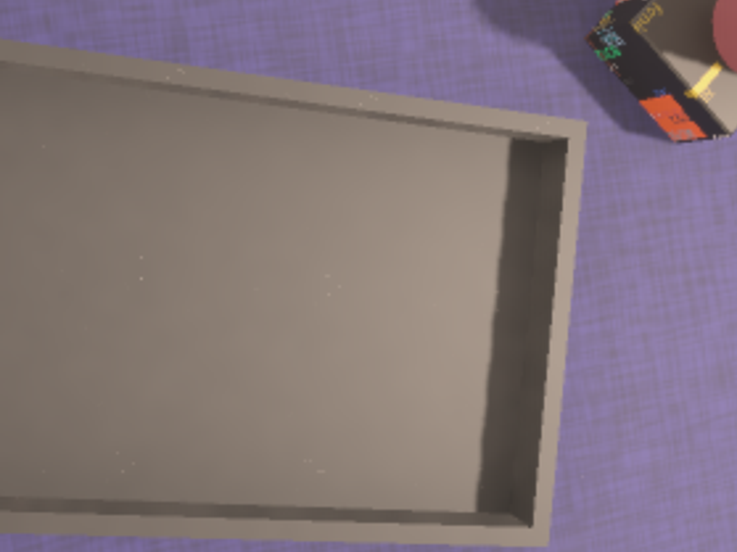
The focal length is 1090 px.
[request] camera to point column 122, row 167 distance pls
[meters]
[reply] Along the camera's viewing axis, point column 122, row 167 is 0.302 metres out.
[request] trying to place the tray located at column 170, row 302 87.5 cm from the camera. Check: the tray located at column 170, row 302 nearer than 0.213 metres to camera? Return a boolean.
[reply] False
